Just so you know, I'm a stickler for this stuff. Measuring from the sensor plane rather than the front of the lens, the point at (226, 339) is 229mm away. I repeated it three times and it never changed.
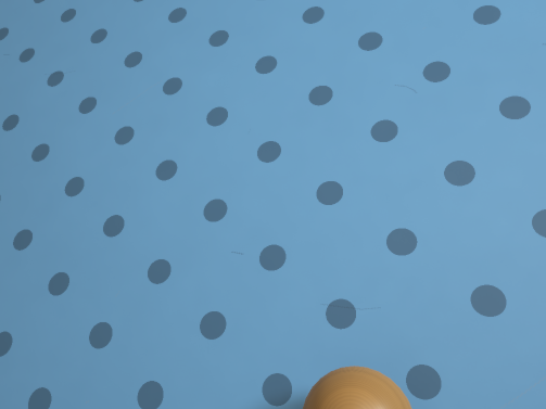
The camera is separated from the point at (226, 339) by 229mm.
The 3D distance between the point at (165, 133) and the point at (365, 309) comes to 162mm.
